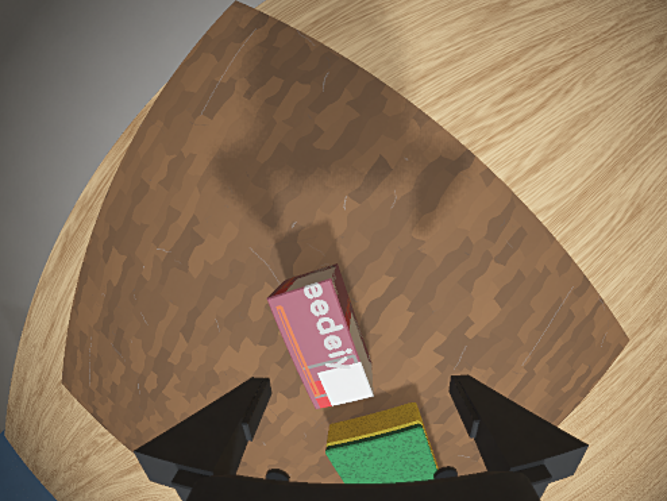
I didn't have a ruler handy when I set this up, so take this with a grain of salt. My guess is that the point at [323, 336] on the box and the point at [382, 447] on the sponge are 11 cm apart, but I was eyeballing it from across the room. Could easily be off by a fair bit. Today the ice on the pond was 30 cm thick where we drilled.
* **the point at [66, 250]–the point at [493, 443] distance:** 33 cm
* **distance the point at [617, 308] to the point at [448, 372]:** 16 cm
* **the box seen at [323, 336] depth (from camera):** 15 cm
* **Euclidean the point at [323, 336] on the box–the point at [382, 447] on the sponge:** 9 cm
